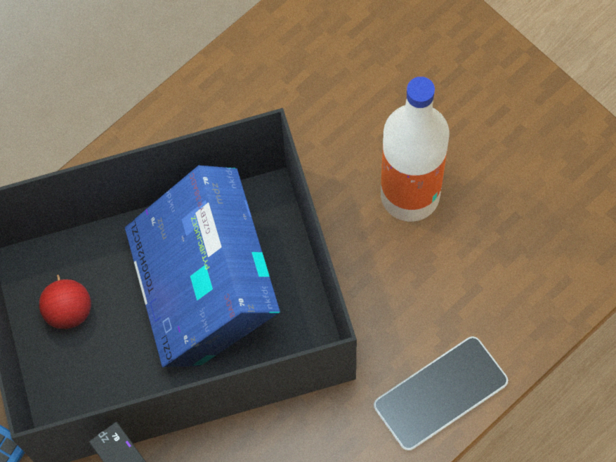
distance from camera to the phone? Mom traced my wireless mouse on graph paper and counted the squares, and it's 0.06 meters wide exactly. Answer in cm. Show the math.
Actual span ~ 7.4 cm
Opposite edges: (423, 368), (457, 418)
Span in pixels = sqrt((457 - 423)**2 + (418 - 368)**2) = 60 px
Focal length ~ 1490 px
Depth = focal length * actual span / span in pixels = 1490 * 7.4 / 60 = 183.8 cm
